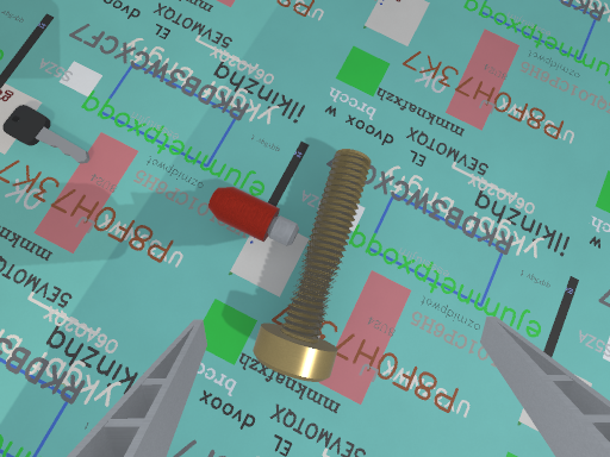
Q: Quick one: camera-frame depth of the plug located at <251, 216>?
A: 157 mm.
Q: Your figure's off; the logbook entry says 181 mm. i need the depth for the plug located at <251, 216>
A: 181 mm.
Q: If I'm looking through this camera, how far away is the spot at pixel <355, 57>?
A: 225 mm.
